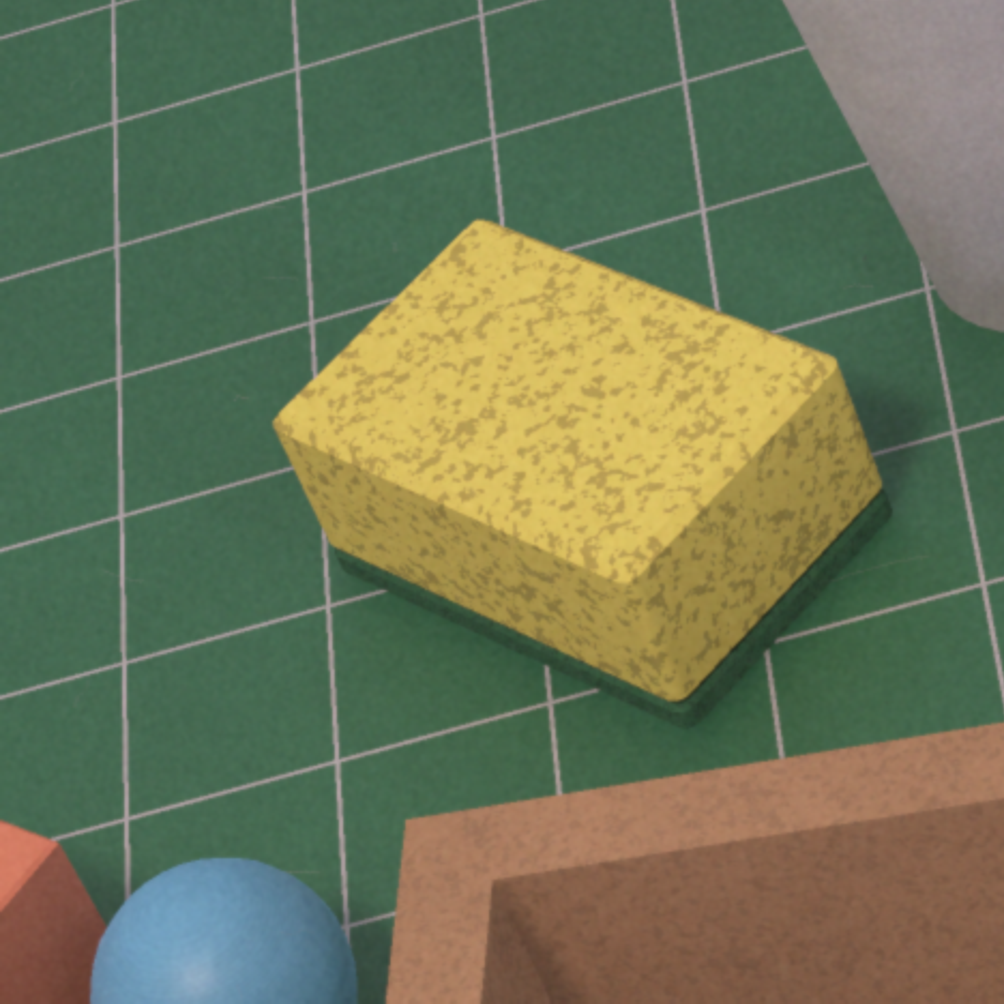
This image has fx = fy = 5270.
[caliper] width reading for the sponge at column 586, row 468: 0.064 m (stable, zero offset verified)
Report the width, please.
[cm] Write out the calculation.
True size = 6.4 cm (your figure)
So the width is 6.4 cm.
